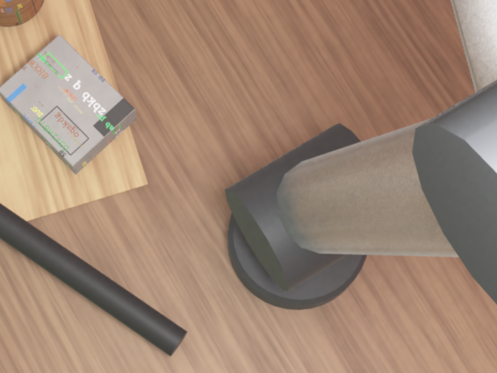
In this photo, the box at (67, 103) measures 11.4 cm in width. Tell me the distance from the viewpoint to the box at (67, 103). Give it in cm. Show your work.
Actual size = 11.4 cm (as stated)
Opposite edges: (27, 62), (108, 145)
Size in pixels = sqrt((108 - 27)^2 + (145 - 62)^2) = 116 px
Focal length: about 1180 px
Distance from the camera = focal length * actual size / size in pixels = 1180 * 11.4 / 116 = 116.0 cm
